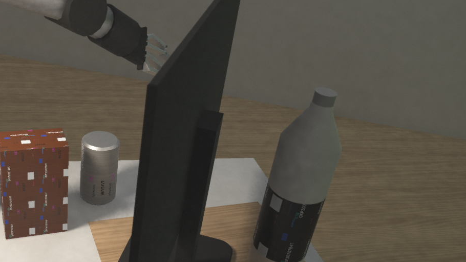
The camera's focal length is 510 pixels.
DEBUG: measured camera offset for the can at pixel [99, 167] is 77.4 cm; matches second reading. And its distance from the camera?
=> 77.4 cm
